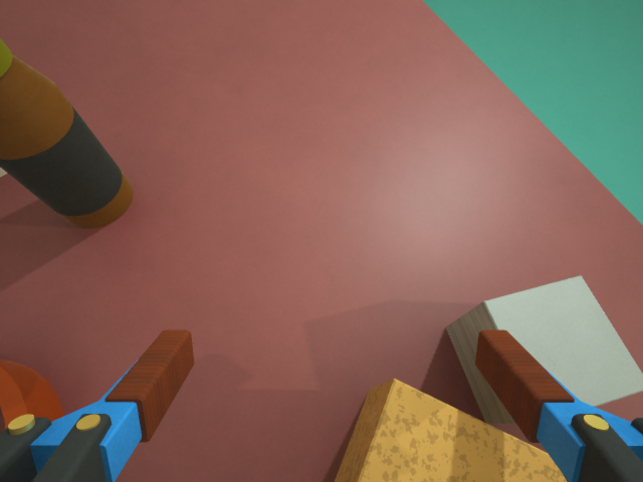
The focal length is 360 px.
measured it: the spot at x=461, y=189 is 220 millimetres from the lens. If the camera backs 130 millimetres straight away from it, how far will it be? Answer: 350 millimetres
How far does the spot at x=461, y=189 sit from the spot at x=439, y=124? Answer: 54 millimetres
